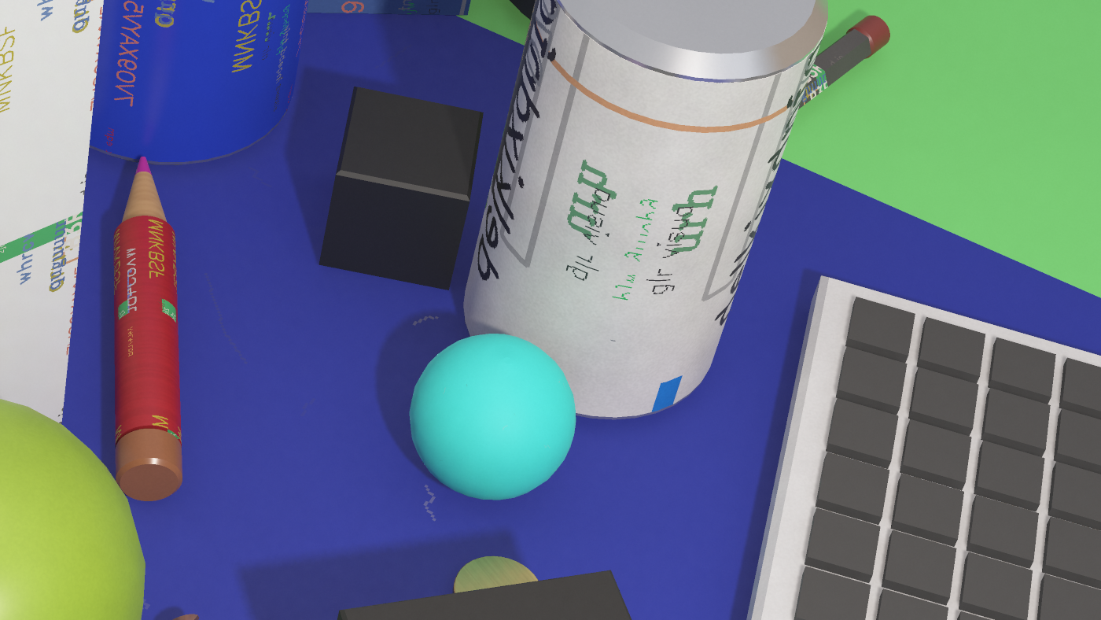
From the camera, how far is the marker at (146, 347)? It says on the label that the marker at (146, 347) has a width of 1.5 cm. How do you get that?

Real size = 1.5 cm (given)
Endpoints: (114, 329), (178, 328)
Size in the image = √((178 - 114)² + (329 - 328)²) = 64 px
Focal length ≈ 2770 px
Distance from the camera = focal length × real size / size in the image = 2770 × 1.5 / 64 = 64.9 cm
